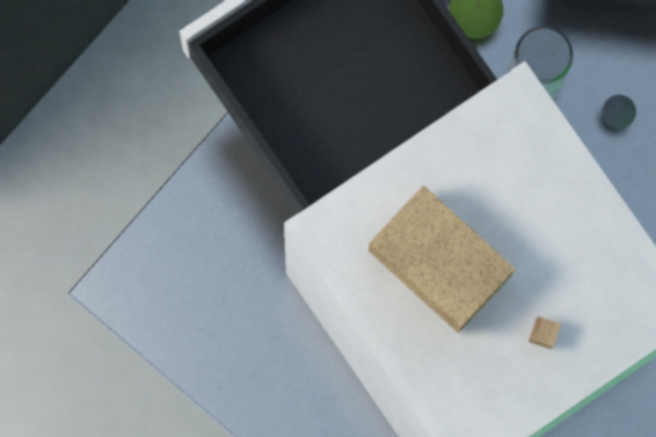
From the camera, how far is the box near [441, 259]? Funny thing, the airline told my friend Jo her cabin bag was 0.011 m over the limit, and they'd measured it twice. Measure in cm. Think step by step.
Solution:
Physical span: about 8.7 cm
Edge pixels: (411, 290), (469, 227)
Span in pixels = sqrt((469 - 411)^2 + (290 - 227)^2) = 86 px
Focal length: about 2710 px
Depth = focal length * physical span / span in pixels = 2710 * 8.7 / 86 = 274.2 cm
